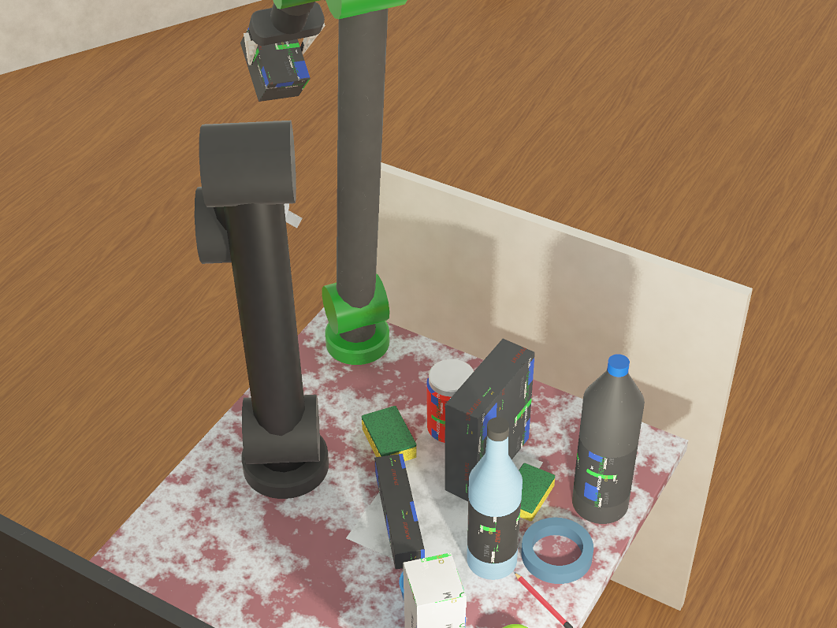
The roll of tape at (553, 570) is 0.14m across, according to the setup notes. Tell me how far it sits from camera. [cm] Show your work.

True span ≈ 14.0 cm (from the question)
Edges: (522, 550), (593, 550)
Span in the image = 593 - 522 = 71 px
Focal length ≈ 1350 px
Depth = focal length * true span / span in the image = 1350 * 14.0 / 71 = 266.2 cm
